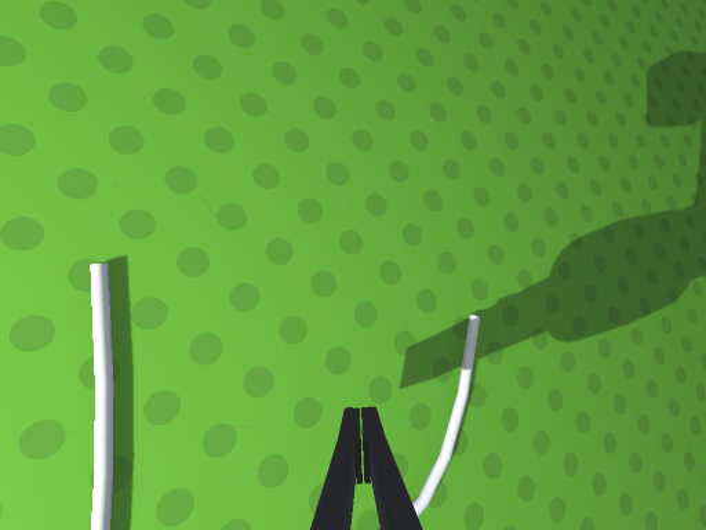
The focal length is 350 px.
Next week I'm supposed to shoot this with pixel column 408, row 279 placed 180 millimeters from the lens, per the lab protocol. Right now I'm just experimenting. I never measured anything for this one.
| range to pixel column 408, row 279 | 218 millimeters |
